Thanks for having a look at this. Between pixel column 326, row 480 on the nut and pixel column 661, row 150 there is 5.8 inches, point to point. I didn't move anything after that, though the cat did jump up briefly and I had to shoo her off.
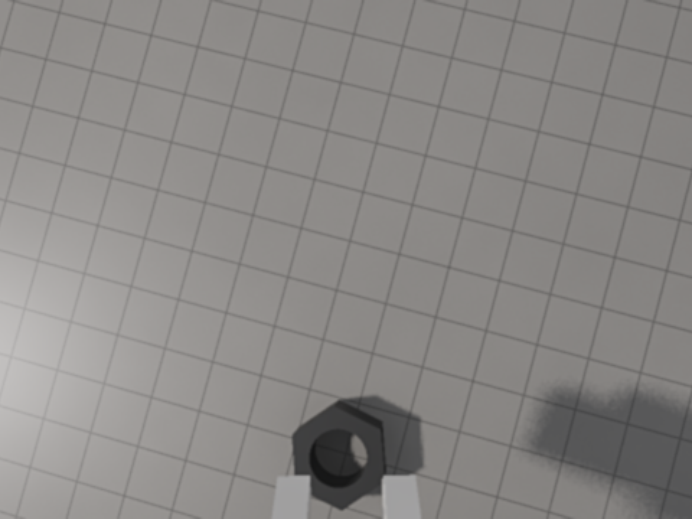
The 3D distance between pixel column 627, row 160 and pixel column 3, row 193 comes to 8.1 inches.
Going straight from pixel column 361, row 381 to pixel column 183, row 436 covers 2.4 inches.
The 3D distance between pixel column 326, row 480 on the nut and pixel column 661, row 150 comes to 5.8 inches.
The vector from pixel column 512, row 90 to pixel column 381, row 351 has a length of 3.7 inches.
